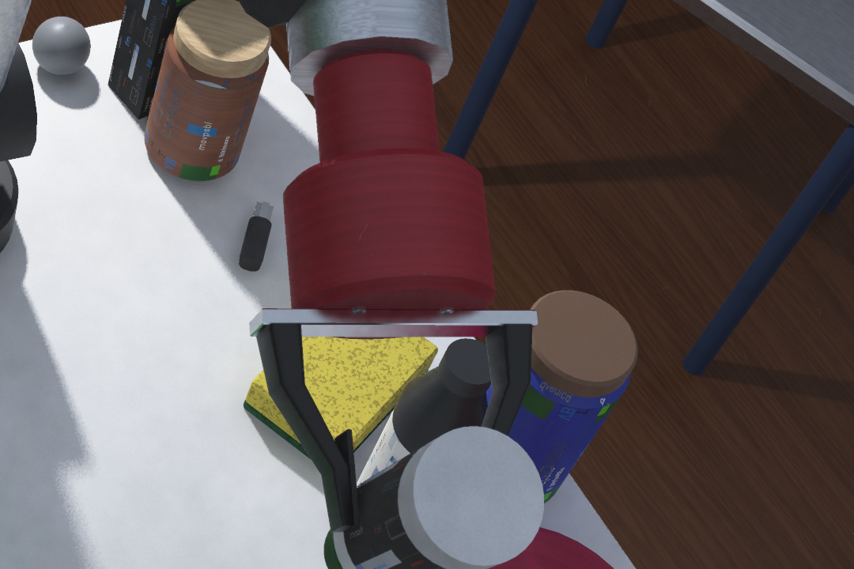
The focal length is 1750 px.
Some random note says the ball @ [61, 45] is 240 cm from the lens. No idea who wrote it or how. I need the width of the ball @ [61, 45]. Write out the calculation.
Depth ≈ 118.8 cm
Edges: (32, 45), (90, 45)
Size in the image = 90 - 32 = 58 px
Real size = depth · size in the image / focal length = 118.8 · 58 / 1750 = 3.9 cm
